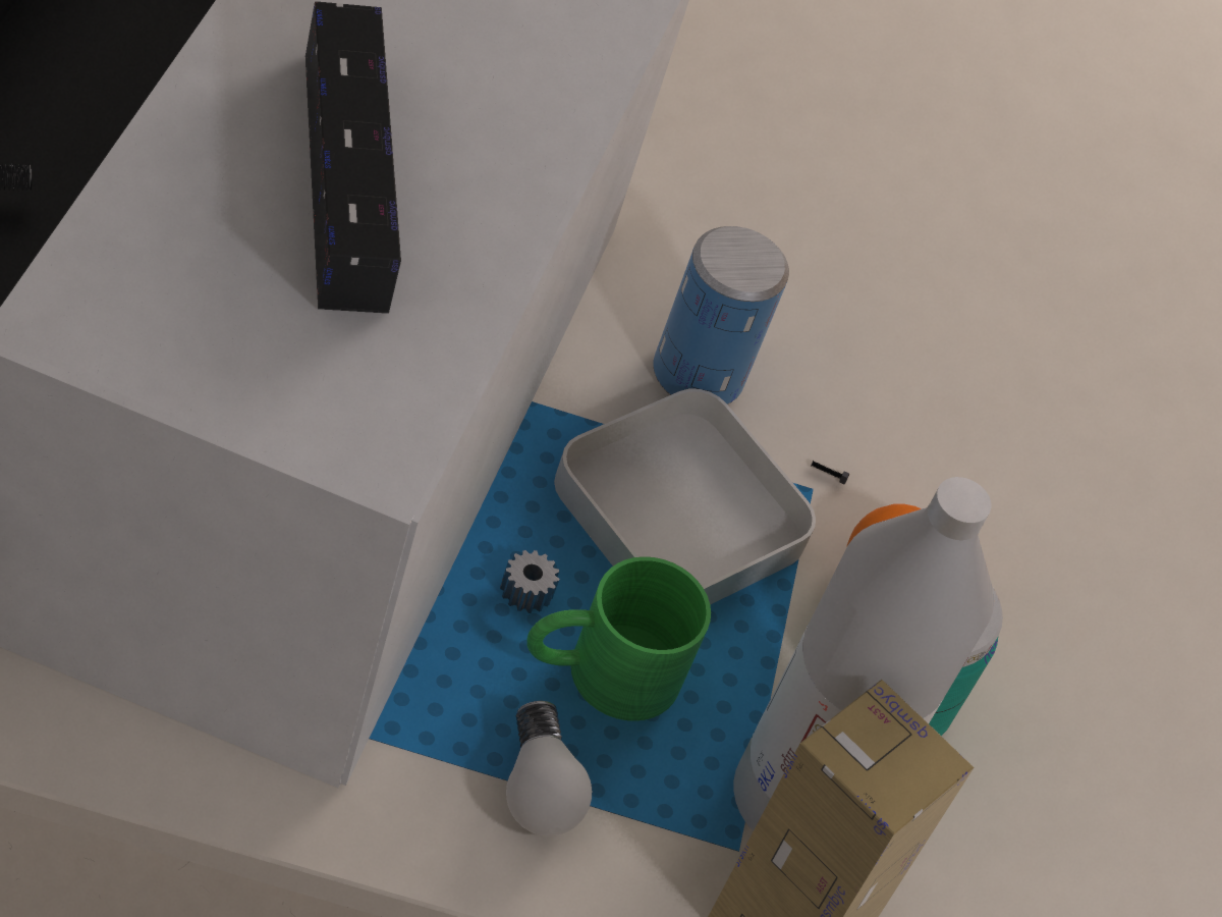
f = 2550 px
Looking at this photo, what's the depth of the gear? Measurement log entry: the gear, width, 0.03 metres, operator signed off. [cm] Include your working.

Real span = 3.0 cm (as stated)
Edge pixels: (504, 573), (555, 590)
Span in the image = √((555 - 504)² + (590 - 573)²) = 54 px
Depth = focal length × real span / span in the image = 2550 × 3.0 / 54 = 141.7 cm
